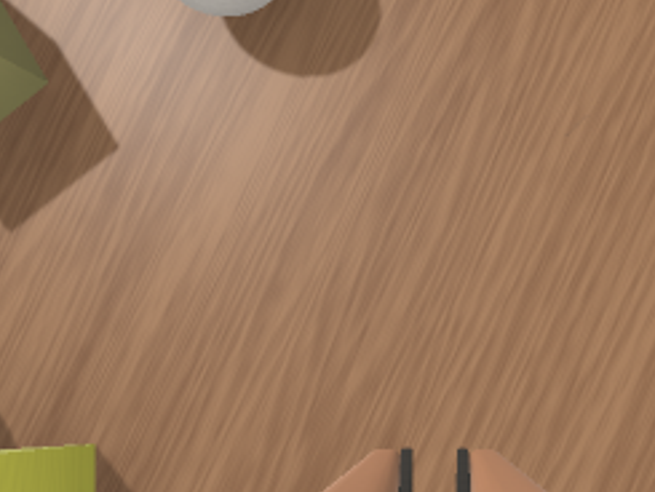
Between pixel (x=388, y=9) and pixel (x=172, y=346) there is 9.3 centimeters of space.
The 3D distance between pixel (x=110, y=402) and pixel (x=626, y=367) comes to 11.7 centimeters.
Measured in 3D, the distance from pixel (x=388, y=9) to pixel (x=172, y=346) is 9.3 centimeters.
